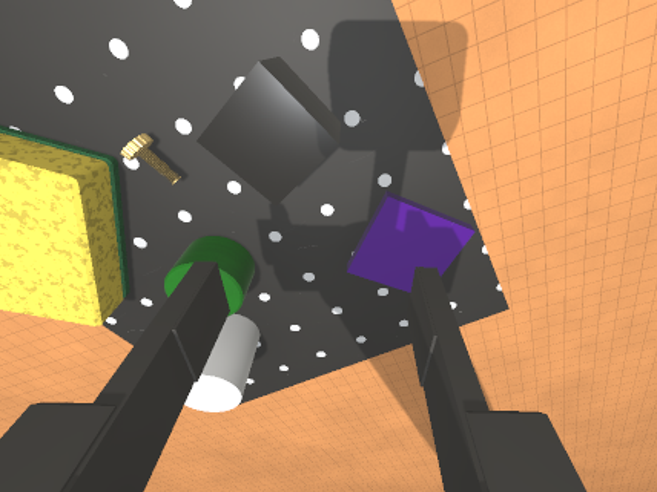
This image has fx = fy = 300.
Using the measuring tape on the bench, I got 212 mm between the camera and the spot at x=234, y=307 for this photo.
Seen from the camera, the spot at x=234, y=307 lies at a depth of 212 mm.
